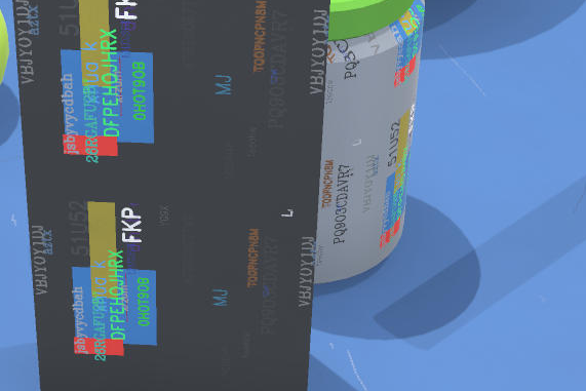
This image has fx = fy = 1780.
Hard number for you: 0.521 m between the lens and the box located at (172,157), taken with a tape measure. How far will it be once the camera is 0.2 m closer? 0.321 m
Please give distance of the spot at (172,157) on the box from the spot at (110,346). 0.081 m
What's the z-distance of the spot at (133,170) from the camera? 0.524 m
